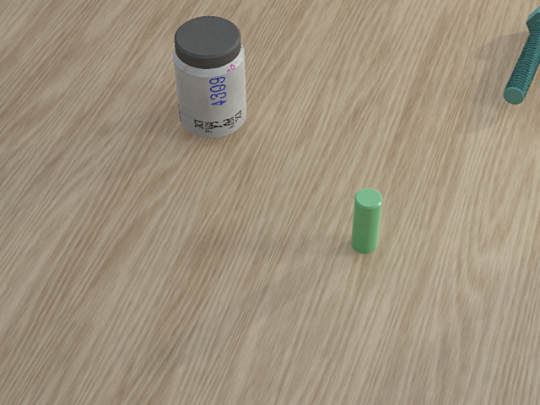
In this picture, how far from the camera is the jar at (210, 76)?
32.6 inches.
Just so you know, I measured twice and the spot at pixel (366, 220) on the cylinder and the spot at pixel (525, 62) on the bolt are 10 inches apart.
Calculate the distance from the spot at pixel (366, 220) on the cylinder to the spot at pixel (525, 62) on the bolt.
10 inches.
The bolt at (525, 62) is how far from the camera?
34.9 inches.
